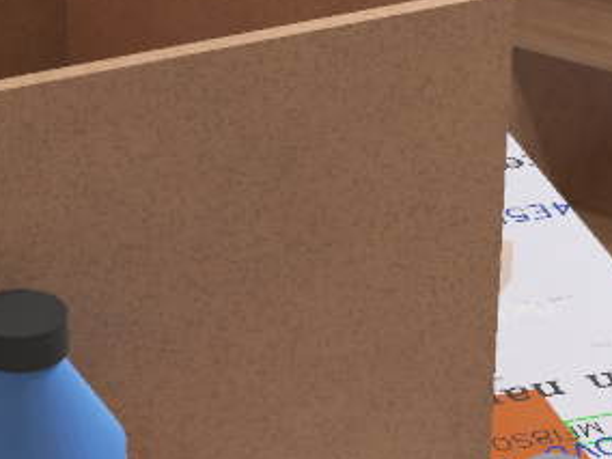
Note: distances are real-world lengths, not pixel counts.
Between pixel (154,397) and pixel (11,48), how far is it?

40.9 cm

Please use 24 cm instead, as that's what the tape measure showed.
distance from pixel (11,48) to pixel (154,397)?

24 cm

